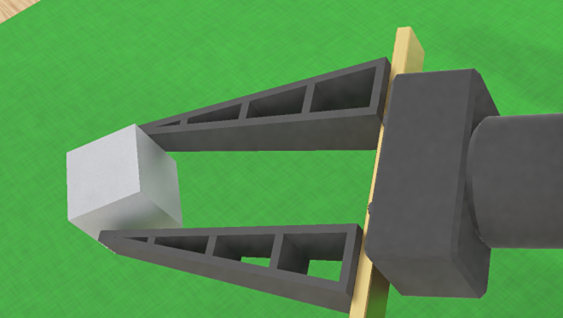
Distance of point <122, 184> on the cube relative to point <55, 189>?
29.4 centimetres
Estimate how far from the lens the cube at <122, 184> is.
37.2 centimetres
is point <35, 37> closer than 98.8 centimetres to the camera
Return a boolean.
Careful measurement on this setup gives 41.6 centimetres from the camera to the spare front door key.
True
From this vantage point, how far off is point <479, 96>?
32.5 centimetres
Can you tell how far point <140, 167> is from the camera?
37.5 centimetres
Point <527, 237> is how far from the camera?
30.3 centimetres
